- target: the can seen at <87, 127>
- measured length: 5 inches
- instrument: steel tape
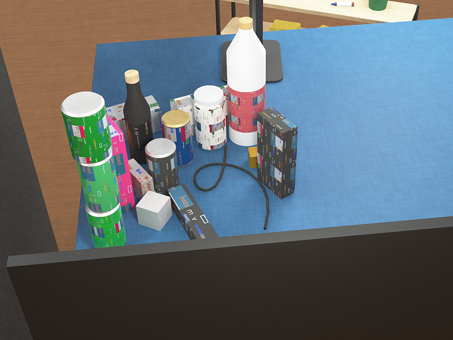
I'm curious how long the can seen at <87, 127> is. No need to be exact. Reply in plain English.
It's 5 inches long.
